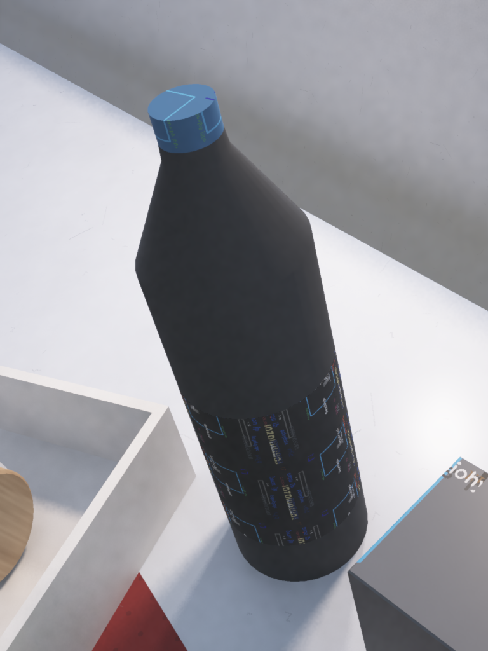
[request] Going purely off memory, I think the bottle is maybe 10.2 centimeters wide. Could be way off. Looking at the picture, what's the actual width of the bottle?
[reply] 8.5 centimeters.
